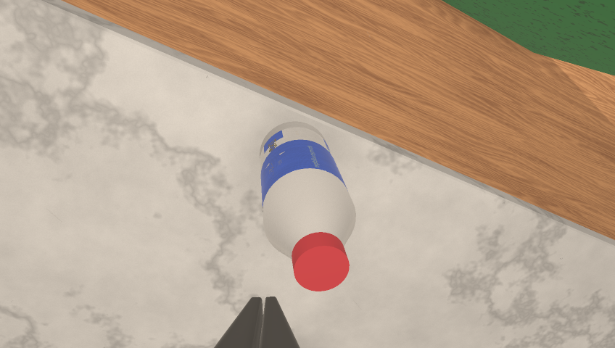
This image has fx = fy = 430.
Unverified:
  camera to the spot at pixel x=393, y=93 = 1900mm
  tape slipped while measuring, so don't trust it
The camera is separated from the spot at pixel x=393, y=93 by 1017mm.
